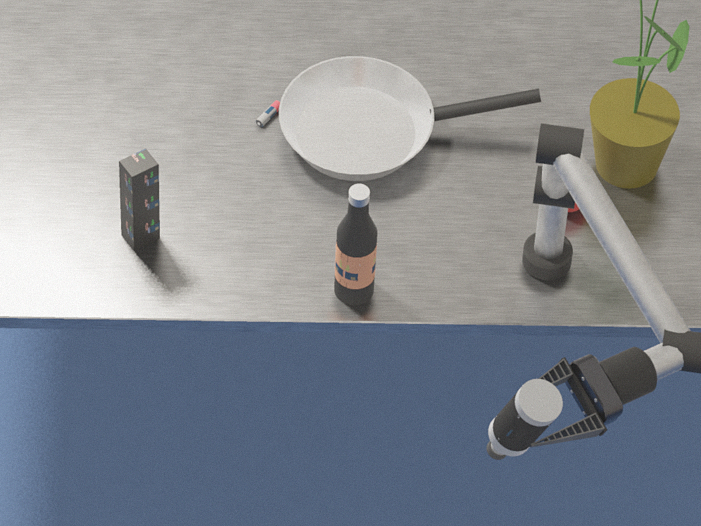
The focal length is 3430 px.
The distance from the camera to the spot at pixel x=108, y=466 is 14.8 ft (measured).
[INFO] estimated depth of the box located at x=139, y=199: 12.9 ft
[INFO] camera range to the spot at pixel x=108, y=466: 14.8 ft
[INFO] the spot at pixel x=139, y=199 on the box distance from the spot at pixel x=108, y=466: 2.2 ft
